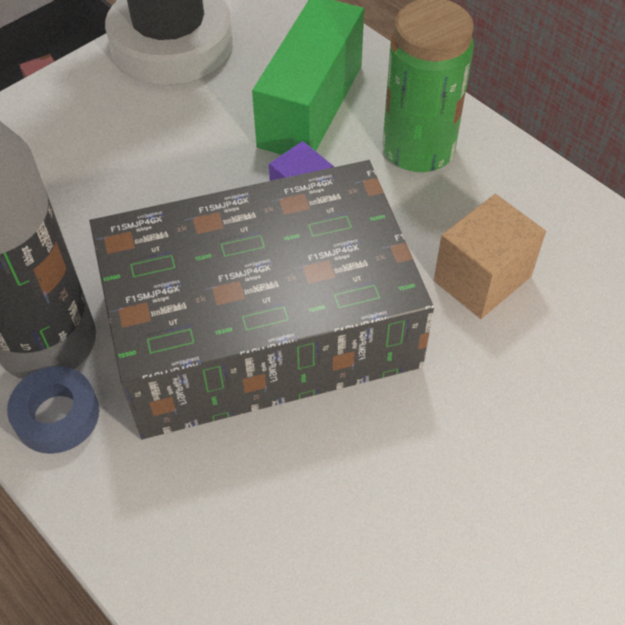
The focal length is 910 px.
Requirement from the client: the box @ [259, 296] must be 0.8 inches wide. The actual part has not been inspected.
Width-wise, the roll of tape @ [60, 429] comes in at 2.3 inches.
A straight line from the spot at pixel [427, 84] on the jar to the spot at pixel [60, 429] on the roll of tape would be 14.8 inches long.
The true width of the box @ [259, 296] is 8.4 inches.
